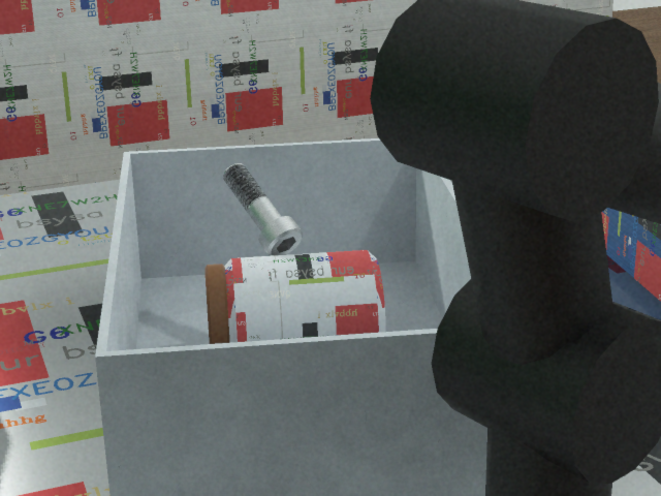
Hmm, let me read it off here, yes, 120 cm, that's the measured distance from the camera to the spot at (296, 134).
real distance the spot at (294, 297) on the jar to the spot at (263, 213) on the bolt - 6.2 cm
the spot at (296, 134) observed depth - 120 cm
